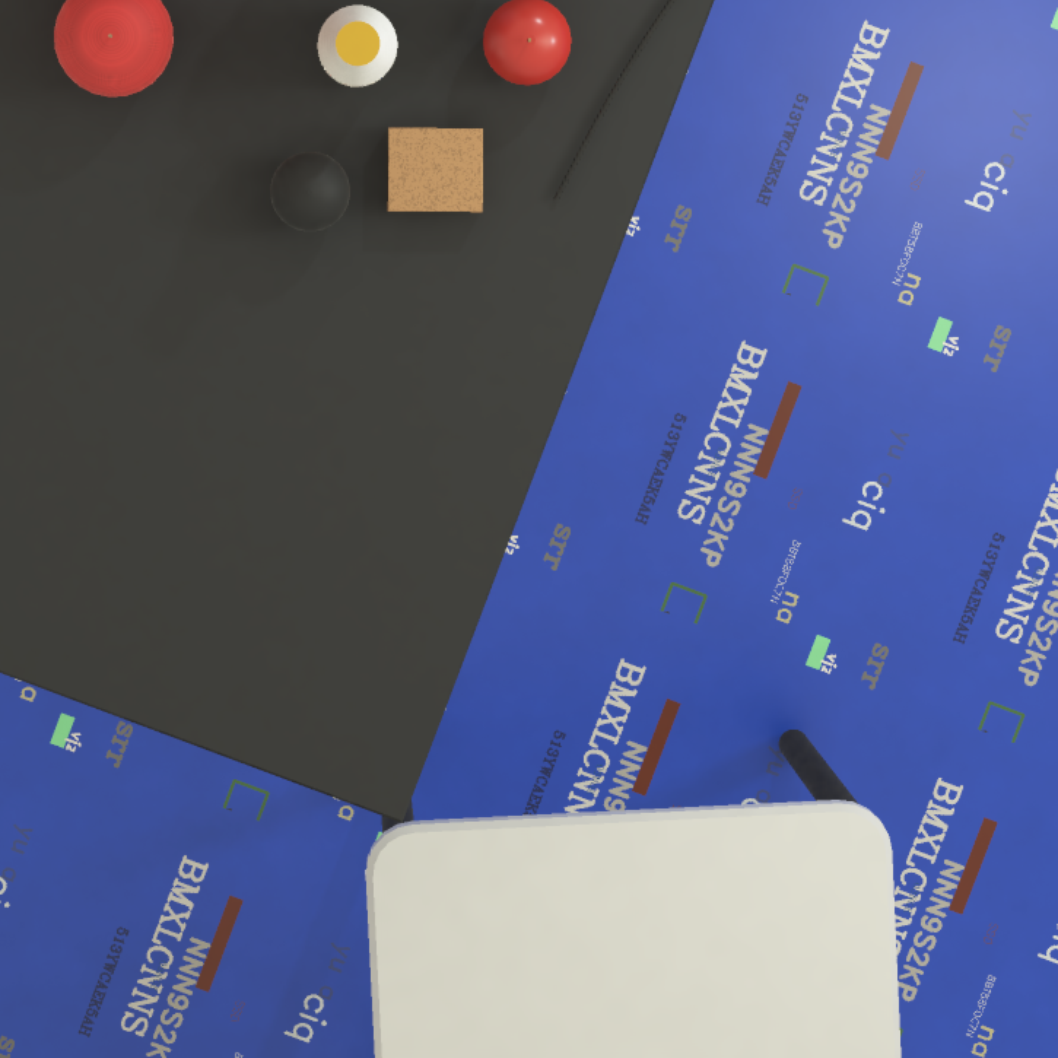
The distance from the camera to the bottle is 270 centimetres.
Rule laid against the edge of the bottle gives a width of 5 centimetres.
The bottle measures 5 centimetres across.
